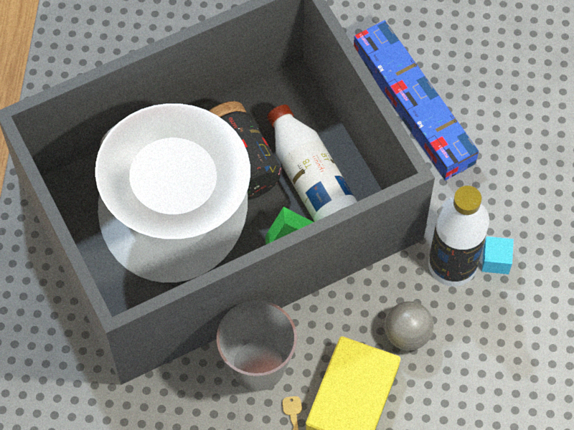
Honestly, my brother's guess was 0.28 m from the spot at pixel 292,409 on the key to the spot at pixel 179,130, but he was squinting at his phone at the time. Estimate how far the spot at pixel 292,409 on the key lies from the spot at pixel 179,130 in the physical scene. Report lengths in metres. 0.35 m
